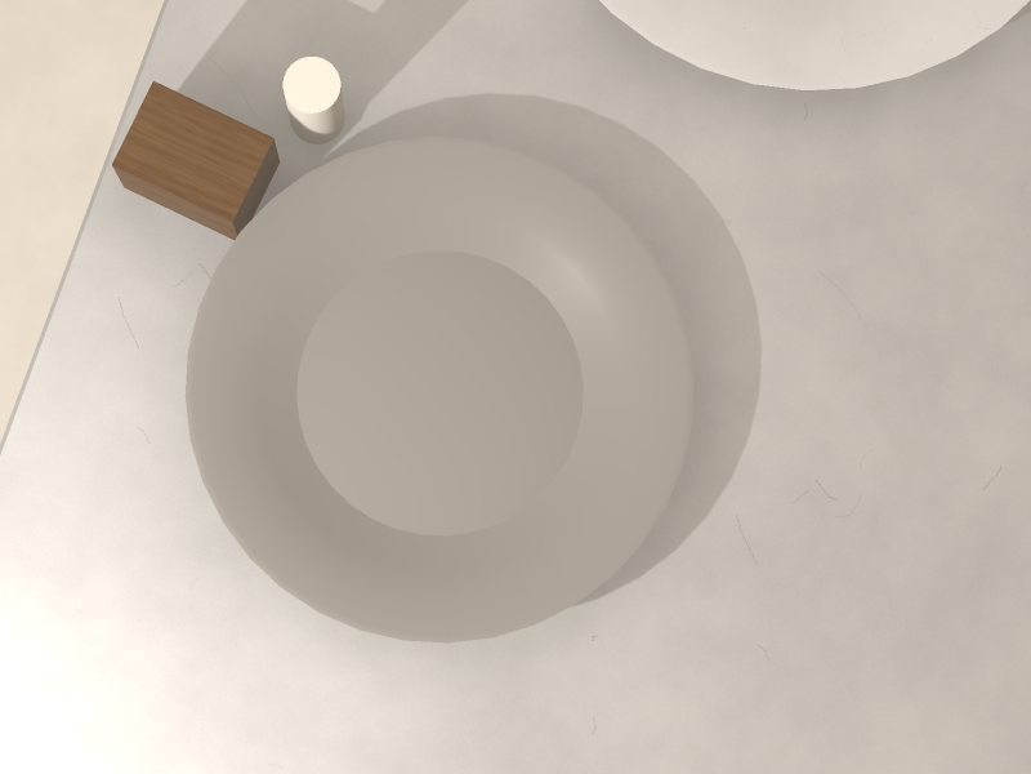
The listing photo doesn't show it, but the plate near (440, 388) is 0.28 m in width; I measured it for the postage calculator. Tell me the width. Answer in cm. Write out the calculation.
True size = 28.0 cm, as given
There's nothing to calculate: the width is 28.0 cm.
